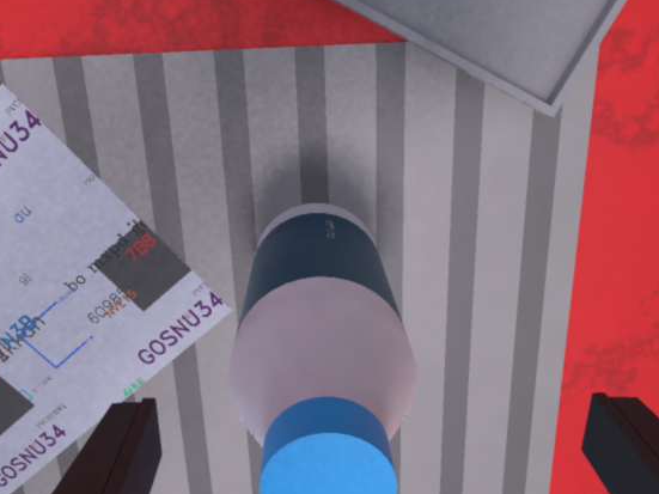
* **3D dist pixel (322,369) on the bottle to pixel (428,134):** 130 mm.
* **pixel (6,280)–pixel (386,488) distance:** 204 mm.
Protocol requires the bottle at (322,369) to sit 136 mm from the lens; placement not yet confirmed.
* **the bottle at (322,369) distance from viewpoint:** 141 mm.
